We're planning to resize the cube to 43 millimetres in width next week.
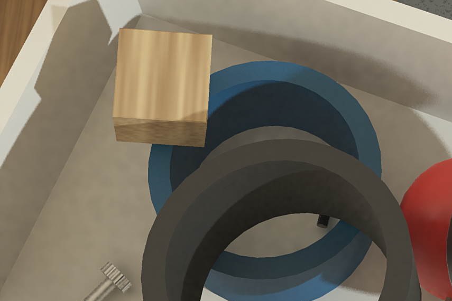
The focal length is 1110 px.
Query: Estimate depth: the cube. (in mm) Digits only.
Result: 415
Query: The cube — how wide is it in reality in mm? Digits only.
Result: 35
